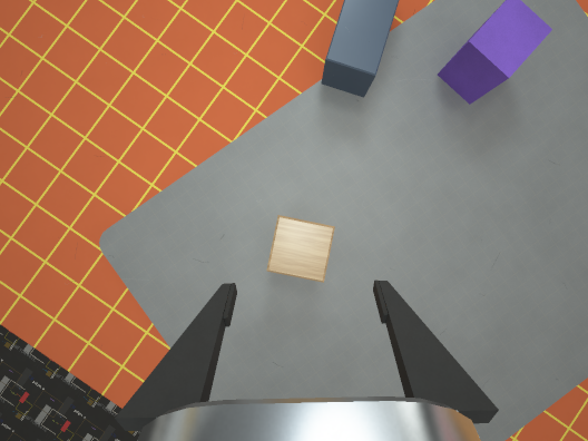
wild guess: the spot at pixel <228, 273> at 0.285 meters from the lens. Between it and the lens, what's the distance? 0.242 meters
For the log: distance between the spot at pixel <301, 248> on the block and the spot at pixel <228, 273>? 0.075 meters
